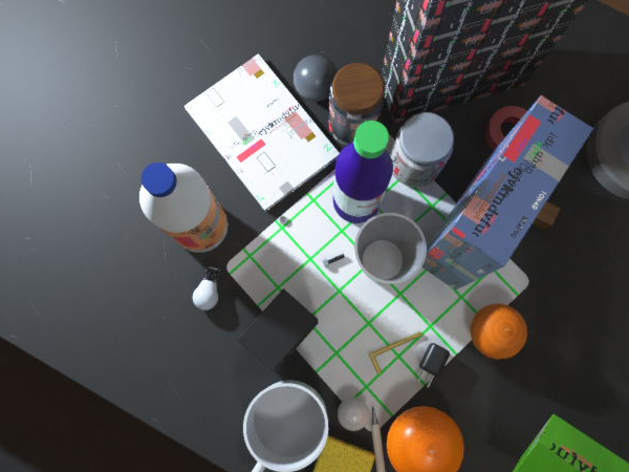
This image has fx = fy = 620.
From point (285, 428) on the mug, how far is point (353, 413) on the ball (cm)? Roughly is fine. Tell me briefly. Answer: approx 9 cm
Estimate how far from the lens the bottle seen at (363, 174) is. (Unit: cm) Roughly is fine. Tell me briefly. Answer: Estimated at 61 cm.
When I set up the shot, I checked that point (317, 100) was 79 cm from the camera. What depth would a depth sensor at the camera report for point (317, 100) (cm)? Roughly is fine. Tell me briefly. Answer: Depth: 79 cm.
